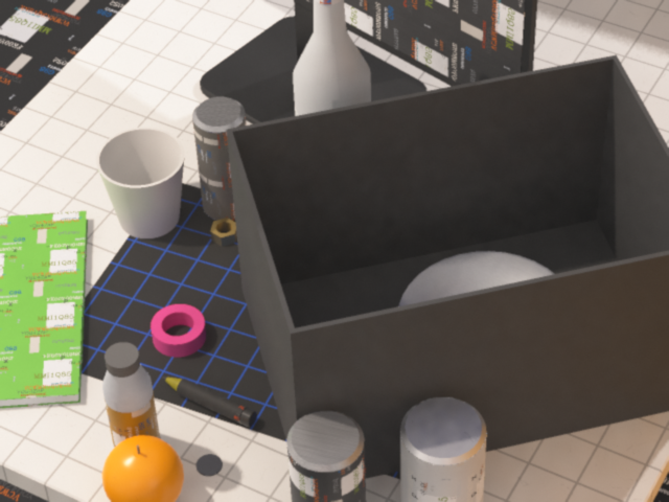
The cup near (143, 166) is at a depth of 1.89 m.
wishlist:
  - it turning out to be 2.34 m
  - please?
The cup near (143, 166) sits 1.89 m from the camera.
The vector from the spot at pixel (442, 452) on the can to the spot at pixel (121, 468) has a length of 0.29 m.
